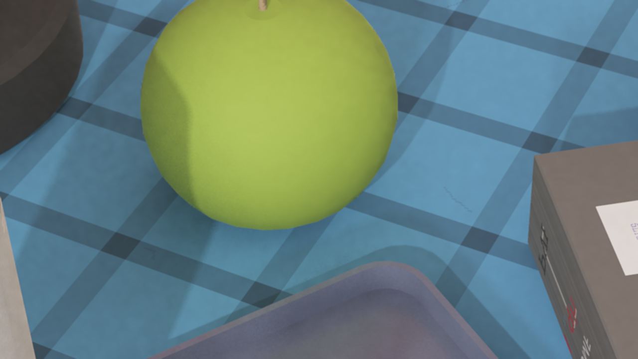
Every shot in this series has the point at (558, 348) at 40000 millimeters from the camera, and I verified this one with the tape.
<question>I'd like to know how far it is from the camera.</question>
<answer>It looks closer to 509 millimeters, so I'd double-check that 40000 millimeters.</answer>
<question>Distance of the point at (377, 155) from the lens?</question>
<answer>523 millimeters</answer>
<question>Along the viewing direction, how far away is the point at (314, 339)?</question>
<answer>511 millimeters</answer>
